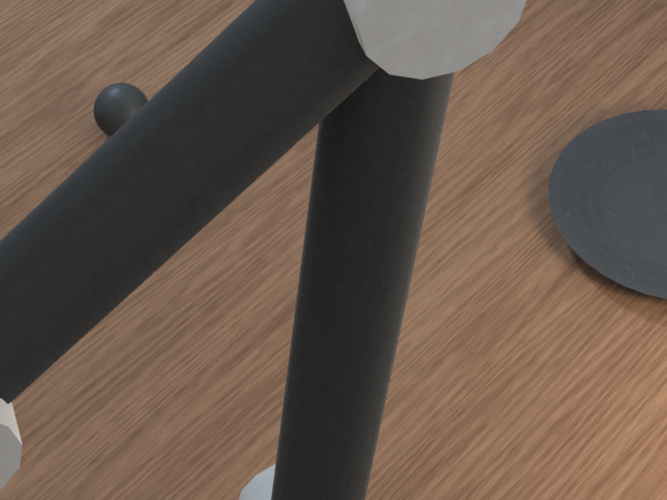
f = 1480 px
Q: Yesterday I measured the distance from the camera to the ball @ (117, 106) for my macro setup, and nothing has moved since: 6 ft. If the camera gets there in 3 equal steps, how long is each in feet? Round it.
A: 2 ft
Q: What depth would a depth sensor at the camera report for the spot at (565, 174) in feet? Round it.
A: approximately 6 ft
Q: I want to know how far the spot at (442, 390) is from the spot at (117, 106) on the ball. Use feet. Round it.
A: approximately 2 ft
